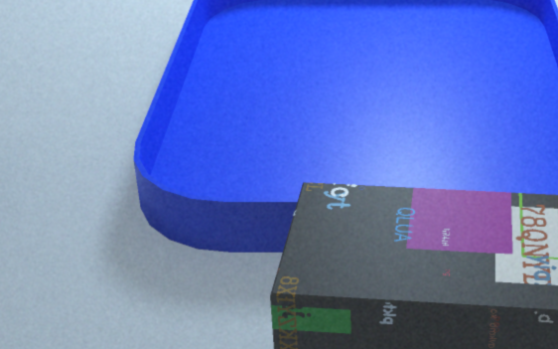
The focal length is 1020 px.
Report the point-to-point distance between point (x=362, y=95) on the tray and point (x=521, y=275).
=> 256 mm.
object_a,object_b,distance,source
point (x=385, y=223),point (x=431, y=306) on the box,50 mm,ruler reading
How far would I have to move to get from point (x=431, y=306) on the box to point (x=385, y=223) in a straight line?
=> 50 mm.
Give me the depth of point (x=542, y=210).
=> 394 mm.
